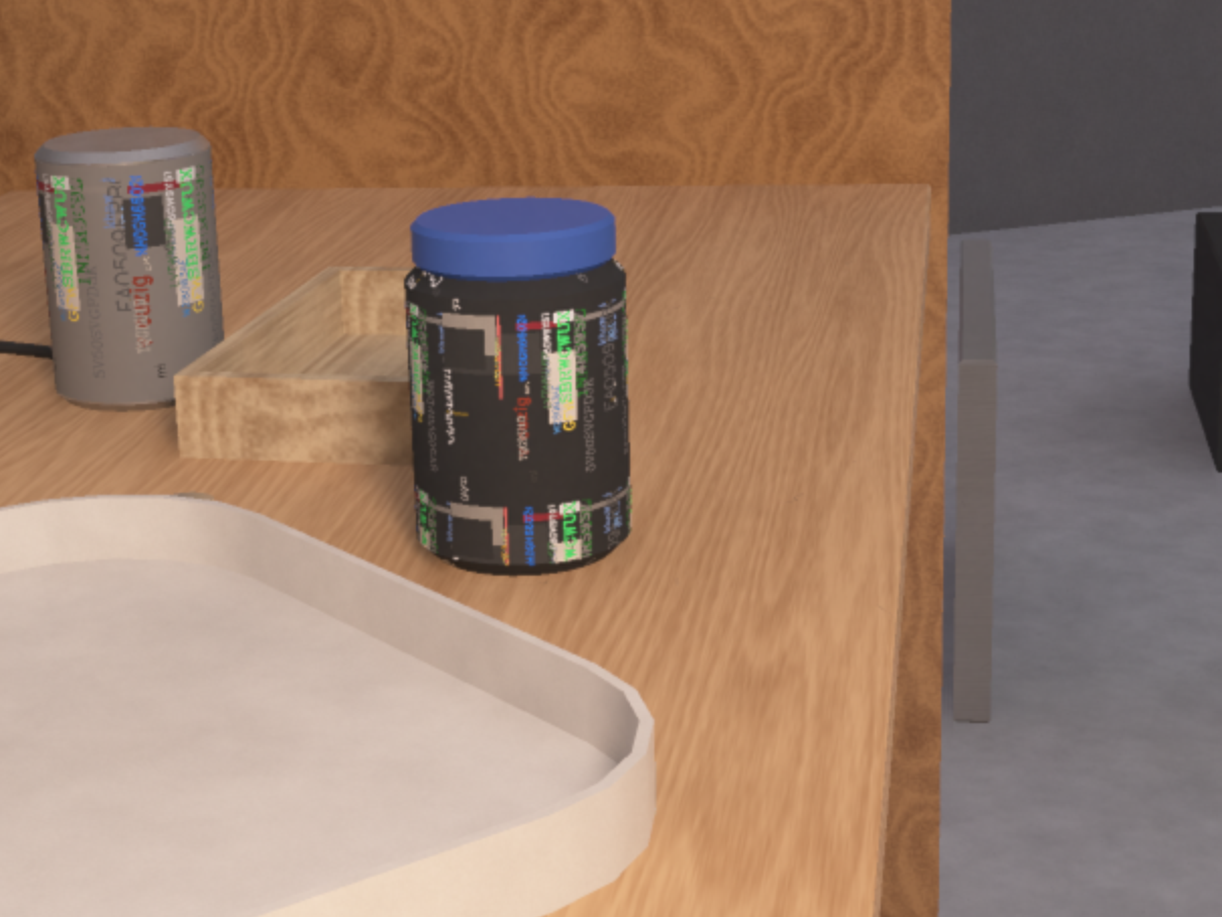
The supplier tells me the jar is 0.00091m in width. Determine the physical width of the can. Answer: 0.072m wide.
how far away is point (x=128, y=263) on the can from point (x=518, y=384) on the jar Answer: Just about 0.277m.
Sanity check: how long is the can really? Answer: I make the can about 0.12m.
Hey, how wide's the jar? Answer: That 0.00091m doesn't fit this picture. I'd estimate 0.071m.
